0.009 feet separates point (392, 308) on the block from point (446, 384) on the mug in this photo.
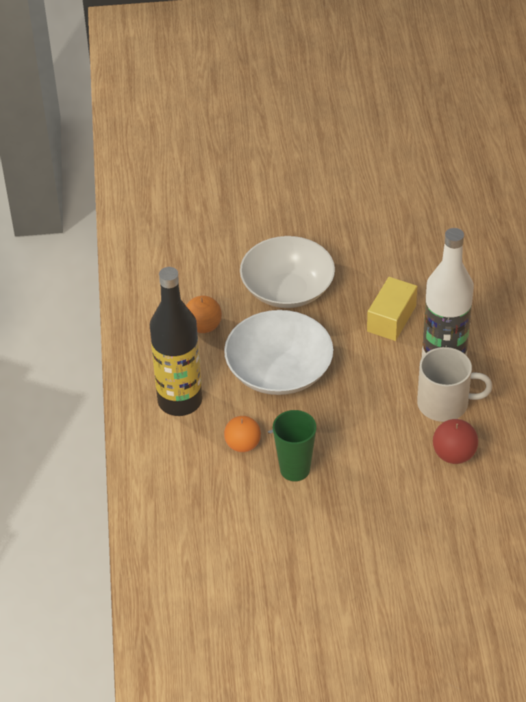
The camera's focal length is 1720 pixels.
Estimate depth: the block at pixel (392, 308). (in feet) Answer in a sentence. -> I'd say 9.7 feet.
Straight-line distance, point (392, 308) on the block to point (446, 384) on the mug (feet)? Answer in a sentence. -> I think there's been a mix-up: it looks like 0.5 feet, not 0.009 feet.
